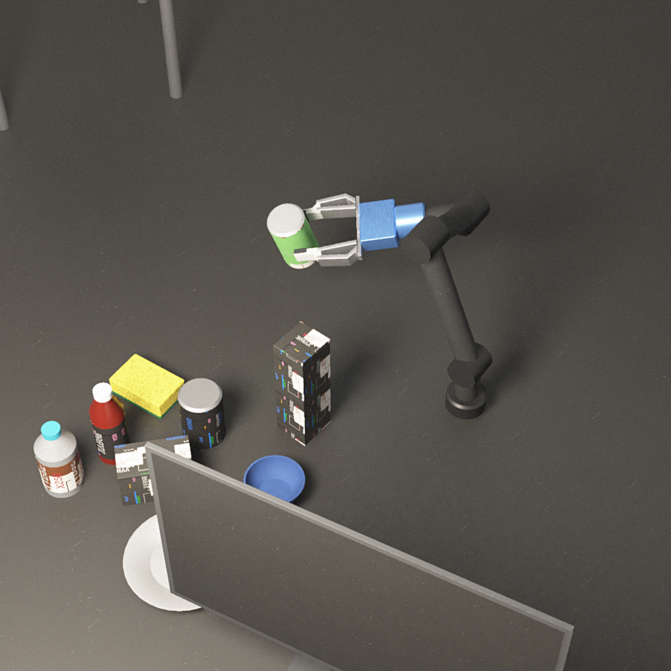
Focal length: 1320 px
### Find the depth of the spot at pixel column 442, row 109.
2.87 meters

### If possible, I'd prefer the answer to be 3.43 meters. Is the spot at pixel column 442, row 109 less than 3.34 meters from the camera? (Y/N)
Y

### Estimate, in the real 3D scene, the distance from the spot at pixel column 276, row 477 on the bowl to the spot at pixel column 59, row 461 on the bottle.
0.36 meters

